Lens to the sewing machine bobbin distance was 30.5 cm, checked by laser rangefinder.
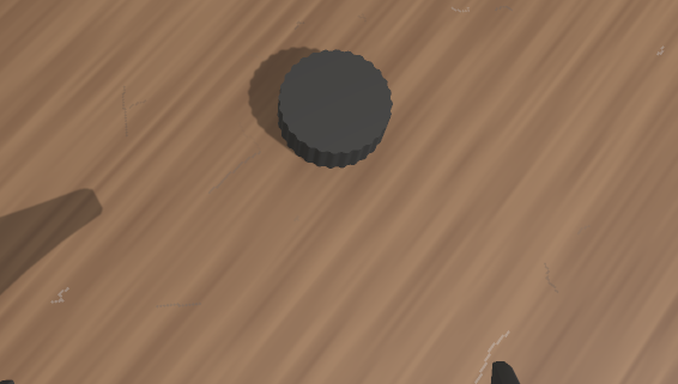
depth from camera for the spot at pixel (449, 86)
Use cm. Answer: 23 cm
